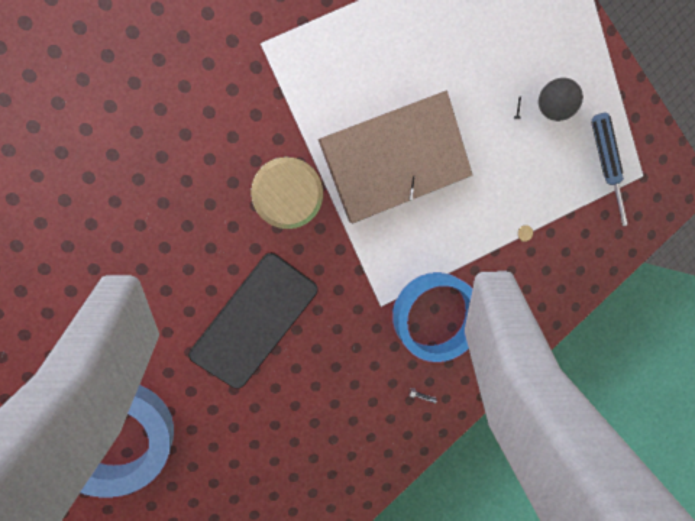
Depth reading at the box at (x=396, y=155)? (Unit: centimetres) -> 48.2 cm.
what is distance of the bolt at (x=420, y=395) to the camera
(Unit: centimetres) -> 55.4 cm.
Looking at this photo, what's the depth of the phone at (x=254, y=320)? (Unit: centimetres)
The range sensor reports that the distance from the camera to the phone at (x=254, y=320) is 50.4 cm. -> 50.4 cm.
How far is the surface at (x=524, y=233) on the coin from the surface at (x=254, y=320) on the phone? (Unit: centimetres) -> 31 cm.
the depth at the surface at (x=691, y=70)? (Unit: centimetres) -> 119.1 cm.
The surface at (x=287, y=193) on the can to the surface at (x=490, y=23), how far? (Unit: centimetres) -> 30 cm.
